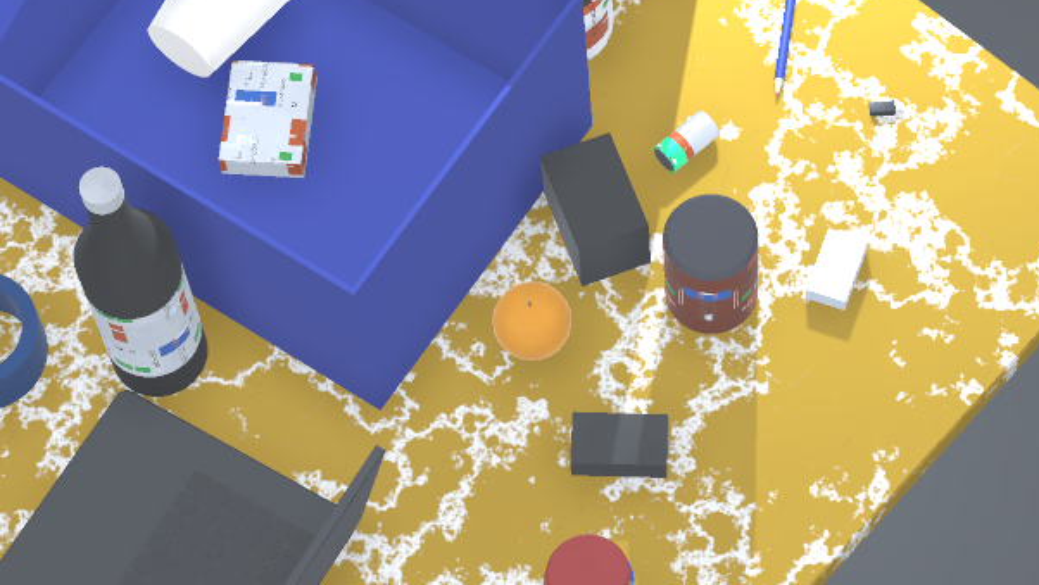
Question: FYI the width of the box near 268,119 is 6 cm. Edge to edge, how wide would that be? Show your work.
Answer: Real size = 6.0 cm (from the question)
There's nothing to calculate: the width is 6.0 cm.
